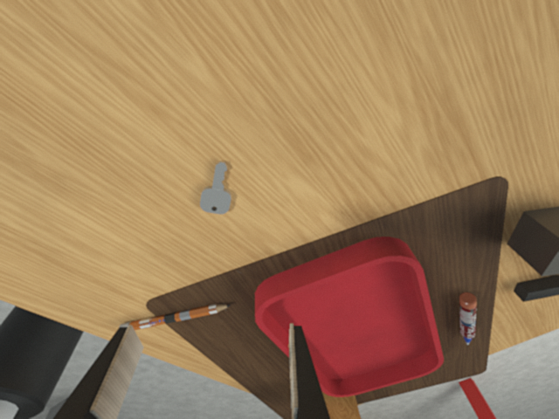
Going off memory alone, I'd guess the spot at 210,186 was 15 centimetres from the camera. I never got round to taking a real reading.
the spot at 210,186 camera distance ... 19 centimetres
